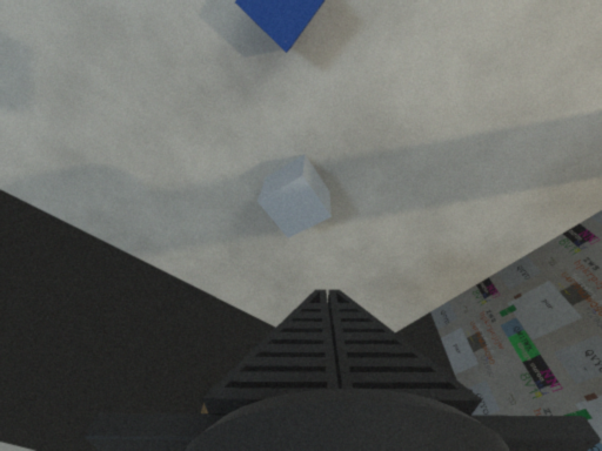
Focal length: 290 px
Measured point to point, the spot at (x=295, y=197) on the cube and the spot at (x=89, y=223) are 20 centimeters apart.
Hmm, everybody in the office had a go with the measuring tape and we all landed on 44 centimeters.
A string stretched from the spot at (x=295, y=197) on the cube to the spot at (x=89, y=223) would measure 44 centimeters.
